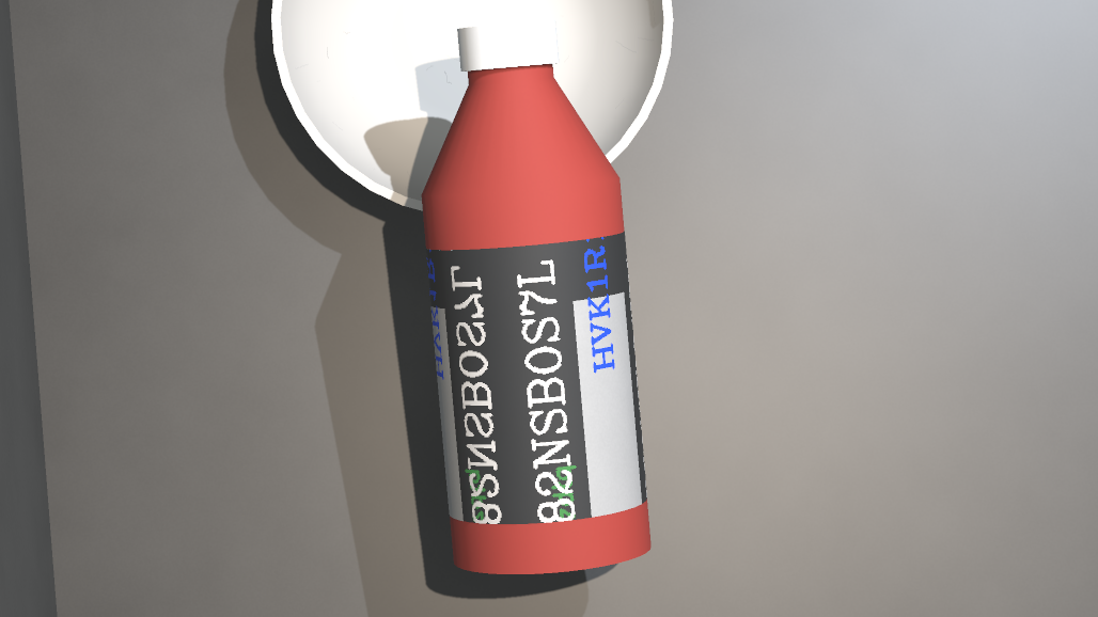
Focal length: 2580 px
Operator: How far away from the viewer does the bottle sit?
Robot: 0.76 meters
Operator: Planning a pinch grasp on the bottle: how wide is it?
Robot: 0.06 meters
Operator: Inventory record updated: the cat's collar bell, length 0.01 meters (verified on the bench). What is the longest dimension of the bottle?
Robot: 0.16 meters
